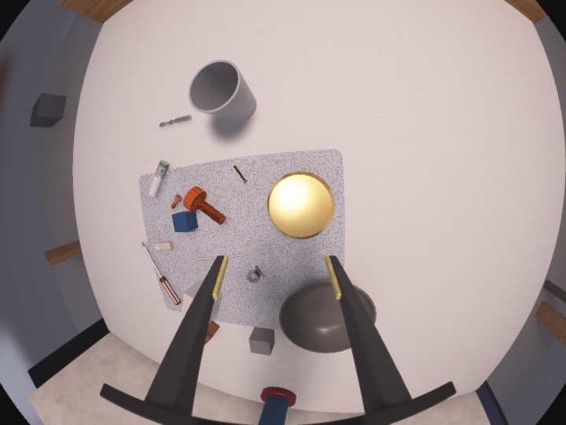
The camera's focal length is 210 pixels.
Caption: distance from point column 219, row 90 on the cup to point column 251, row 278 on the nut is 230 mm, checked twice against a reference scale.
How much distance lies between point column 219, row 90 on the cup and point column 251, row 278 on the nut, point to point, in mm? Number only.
230
